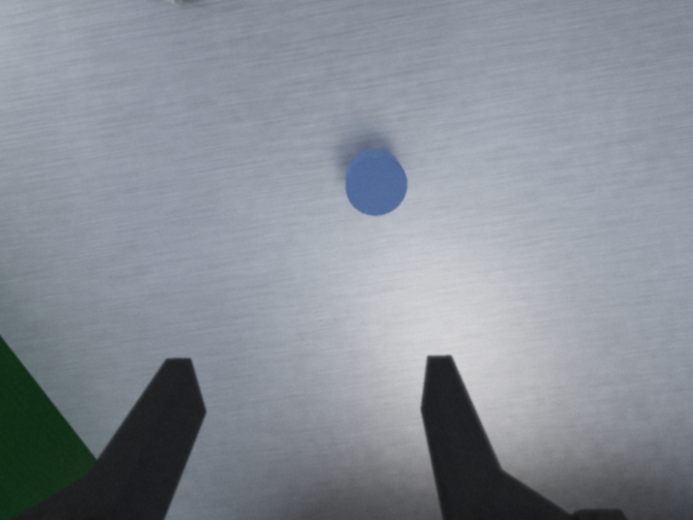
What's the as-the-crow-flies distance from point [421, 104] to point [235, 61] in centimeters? approximately 13.2 cm
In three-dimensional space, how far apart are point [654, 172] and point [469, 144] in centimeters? approximately 15.4 cm
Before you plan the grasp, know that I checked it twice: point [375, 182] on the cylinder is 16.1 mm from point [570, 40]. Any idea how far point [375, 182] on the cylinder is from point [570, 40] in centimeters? Roughly 16.1 cm. The 16.1 mm figure must have the wrong number or unit.
